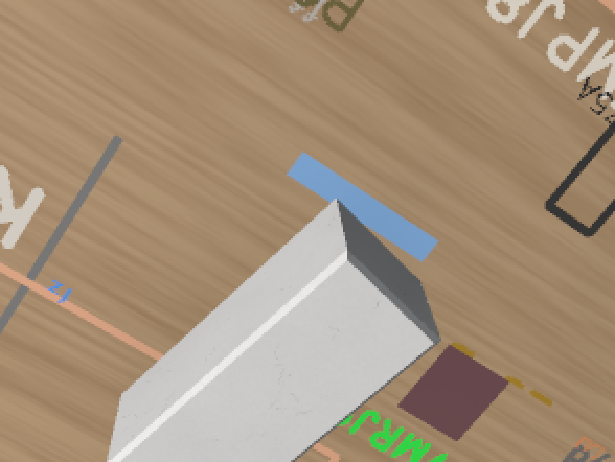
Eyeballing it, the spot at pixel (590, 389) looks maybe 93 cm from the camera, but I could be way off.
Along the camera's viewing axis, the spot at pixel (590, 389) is 26.9 cm out.
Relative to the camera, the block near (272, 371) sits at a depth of 22.5 cm.
